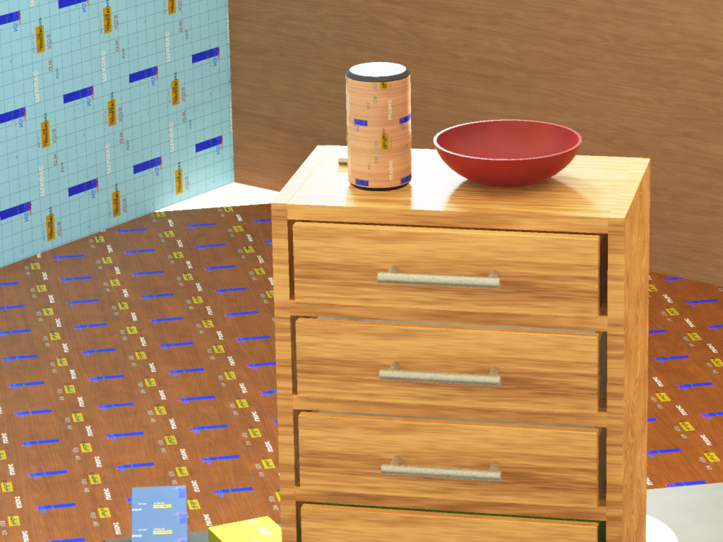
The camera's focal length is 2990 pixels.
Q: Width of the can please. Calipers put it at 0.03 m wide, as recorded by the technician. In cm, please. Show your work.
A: Actual size ≈ 3.0 cm (from the question)
There's nothing to calculate: the width is 3.0 cm.
